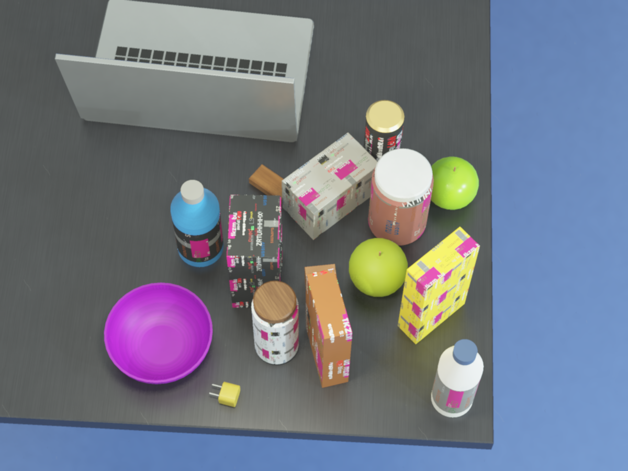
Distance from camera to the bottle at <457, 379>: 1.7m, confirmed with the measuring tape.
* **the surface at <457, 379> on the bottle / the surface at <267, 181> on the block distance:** 0.45m
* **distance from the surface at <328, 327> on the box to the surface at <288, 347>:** 0.13m
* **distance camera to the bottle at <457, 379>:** 1.7m
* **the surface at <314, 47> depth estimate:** 2.09m
